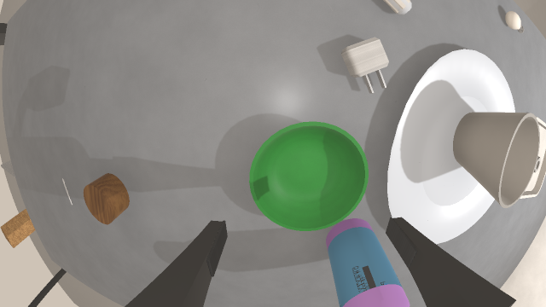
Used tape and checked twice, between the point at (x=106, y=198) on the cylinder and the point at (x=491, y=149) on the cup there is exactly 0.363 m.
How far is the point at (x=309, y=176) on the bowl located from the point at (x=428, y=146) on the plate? 0.124 m
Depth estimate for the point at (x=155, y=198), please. 0.201 m
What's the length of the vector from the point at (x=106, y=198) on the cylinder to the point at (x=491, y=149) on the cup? 0.363 m
